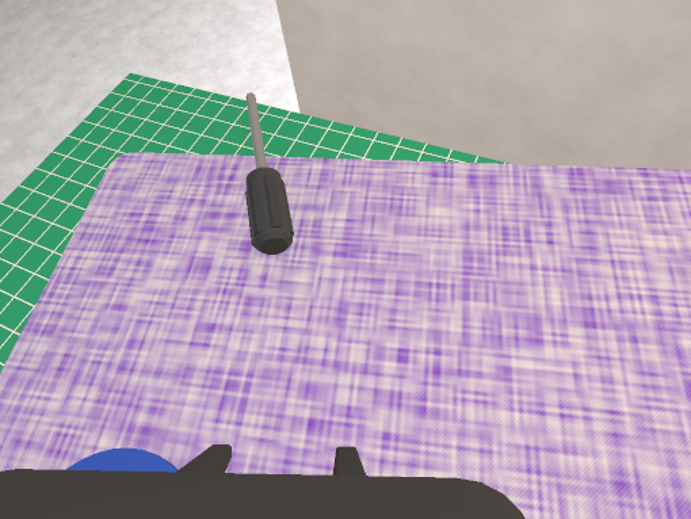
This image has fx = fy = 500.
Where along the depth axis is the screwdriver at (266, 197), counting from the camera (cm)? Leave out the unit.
28.3
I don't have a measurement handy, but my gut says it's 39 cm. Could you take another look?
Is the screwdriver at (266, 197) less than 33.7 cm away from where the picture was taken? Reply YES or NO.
YES
